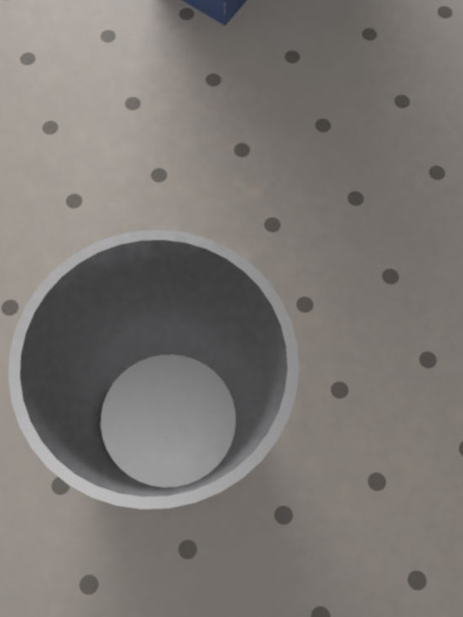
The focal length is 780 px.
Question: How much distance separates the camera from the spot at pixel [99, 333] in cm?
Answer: The spot at pixel [99, 333] sits about 24.5 cm away.

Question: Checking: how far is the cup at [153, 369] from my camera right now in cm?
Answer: Approximately 27.6 cm.

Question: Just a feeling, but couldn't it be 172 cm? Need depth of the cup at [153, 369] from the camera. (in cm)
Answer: Approximately 27.6 cm.

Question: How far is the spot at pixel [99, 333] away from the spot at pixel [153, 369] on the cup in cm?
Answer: Straight line: 3.6 cm.

